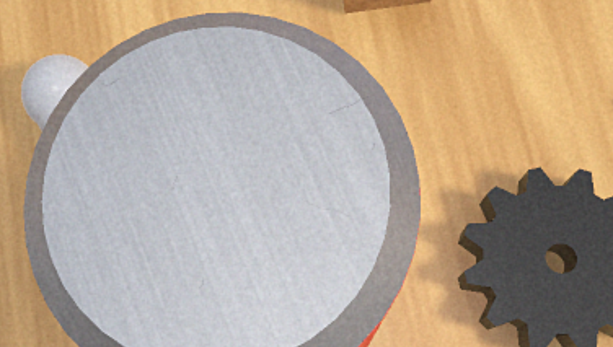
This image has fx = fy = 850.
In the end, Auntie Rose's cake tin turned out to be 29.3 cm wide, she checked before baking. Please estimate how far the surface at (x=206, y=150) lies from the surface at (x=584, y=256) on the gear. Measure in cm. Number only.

14.4

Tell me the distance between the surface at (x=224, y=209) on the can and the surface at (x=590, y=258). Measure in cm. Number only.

14.4

